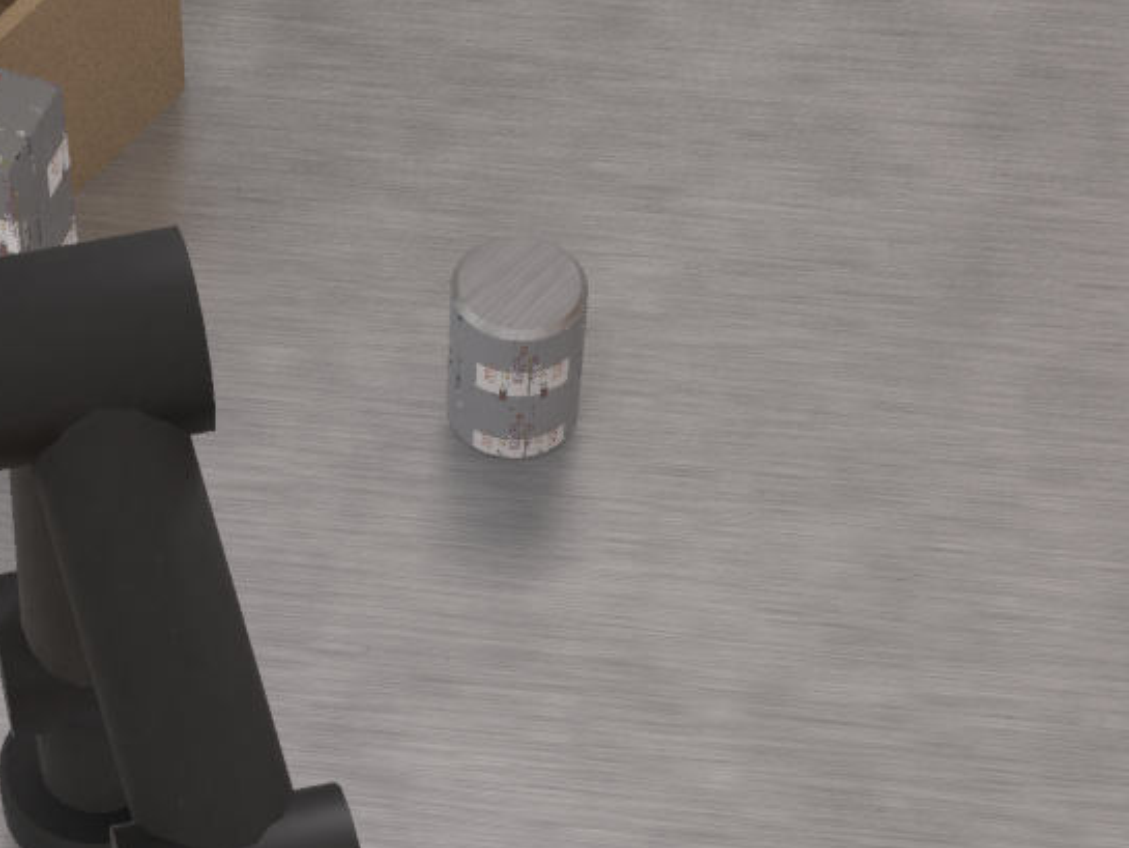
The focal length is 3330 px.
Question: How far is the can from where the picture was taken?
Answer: 177 centimetres.

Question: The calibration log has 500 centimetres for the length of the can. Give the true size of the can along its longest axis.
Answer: About 13 centimetres, going by the photo. Is 500 centimetres a typo?

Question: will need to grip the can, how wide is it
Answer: 7 centimetres.

